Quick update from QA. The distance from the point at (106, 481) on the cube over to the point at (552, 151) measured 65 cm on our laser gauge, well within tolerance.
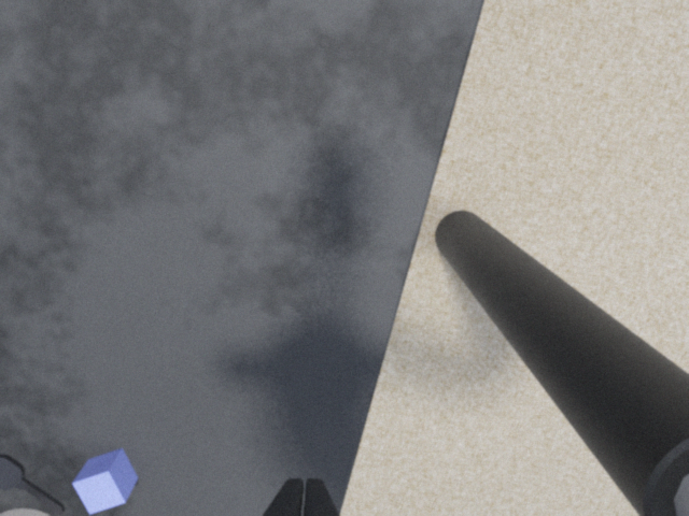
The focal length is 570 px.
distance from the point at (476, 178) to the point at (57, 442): 59 cm
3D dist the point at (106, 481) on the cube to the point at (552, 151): 65 cm
